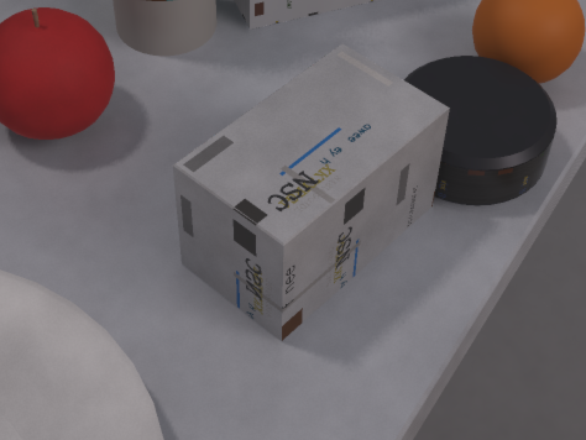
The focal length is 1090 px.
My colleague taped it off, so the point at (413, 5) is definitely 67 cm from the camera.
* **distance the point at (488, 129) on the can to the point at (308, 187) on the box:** 13 cm.
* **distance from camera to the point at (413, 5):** 67 cm.
